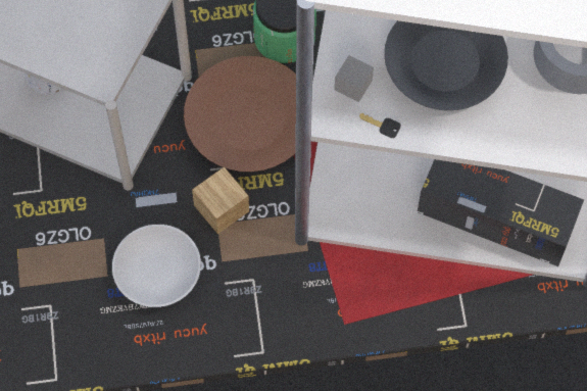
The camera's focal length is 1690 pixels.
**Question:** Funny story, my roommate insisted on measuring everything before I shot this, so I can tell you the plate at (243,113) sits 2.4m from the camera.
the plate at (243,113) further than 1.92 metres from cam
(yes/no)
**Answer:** yes

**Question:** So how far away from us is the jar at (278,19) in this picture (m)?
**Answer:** 2.36 metres

